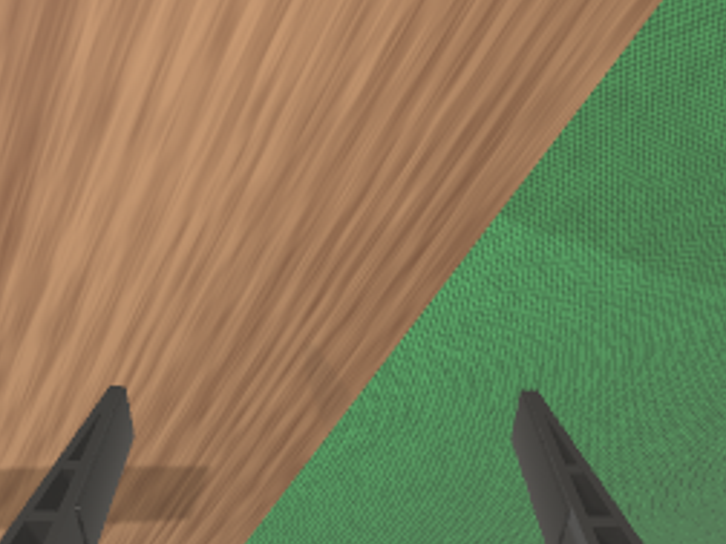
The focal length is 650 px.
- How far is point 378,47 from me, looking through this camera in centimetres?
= 21.7
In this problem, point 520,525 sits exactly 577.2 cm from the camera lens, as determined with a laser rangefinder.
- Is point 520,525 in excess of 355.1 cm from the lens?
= Yes
